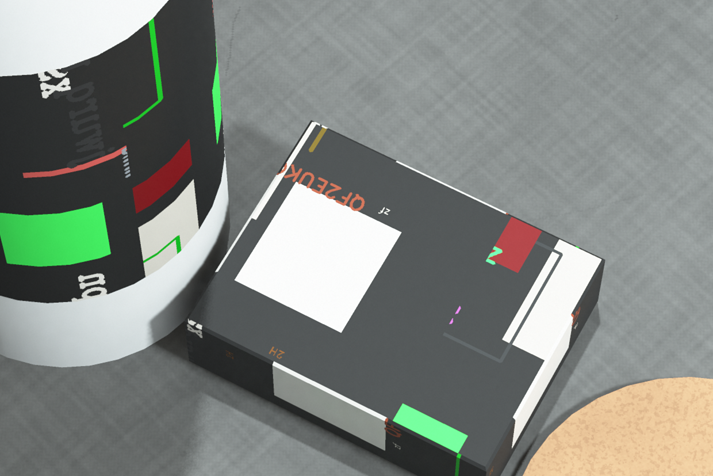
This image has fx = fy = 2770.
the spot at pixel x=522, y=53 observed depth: 797 mm
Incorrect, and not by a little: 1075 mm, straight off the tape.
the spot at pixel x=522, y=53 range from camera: 1075 mm
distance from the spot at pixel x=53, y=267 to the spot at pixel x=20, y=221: 35 mm
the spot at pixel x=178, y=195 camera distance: 942 mm
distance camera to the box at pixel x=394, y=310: 984 mm
